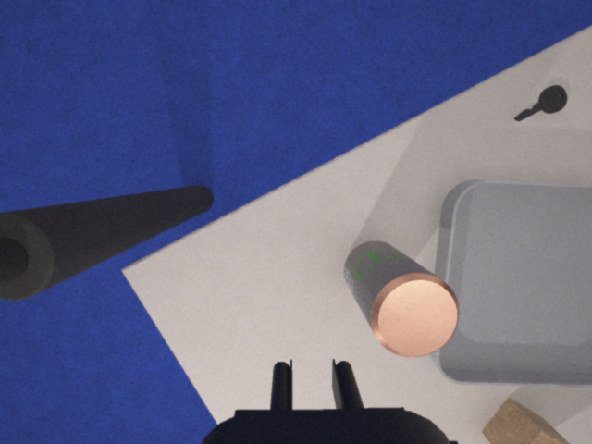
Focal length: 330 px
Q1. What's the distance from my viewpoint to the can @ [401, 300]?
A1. 23.4 cm

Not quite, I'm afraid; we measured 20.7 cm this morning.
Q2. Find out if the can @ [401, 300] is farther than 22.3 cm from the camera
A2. no

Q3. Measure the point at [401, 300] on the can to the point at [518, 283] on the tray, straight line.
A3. 18.9 cm

